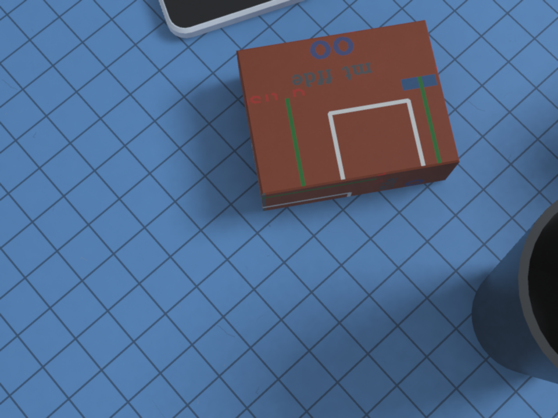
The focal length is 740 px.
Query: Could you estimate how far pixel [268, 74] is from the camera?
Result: 0.325 m
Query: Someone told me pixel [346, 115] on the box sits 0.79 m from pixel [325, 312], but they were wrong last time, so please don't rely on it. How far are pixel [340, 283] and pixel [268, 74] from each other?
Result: 0.099 m
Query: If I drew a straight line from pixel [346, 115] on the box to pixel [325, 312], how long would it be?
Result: 0.087 m
